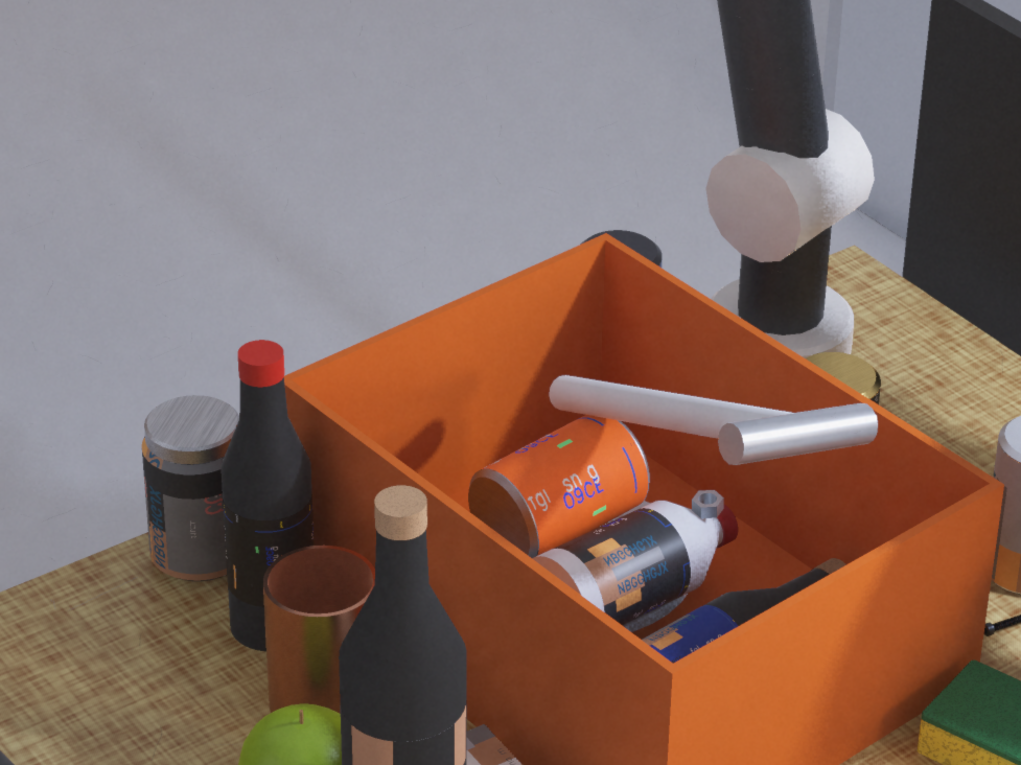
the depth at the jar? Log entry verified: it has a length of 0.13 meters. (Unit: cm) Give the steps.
Actual span ≈ 13.0 cm (from the question)
Edge pixels: (178, 578), (193, 395)
Apparent span = √((193 - 178)² + (578 - 395)²) = 184 px
Focal length ≈ 2910 px
Depth = focal length · actual span / apparent span = 2910 · 13.0 / 184 = 205.6 cm
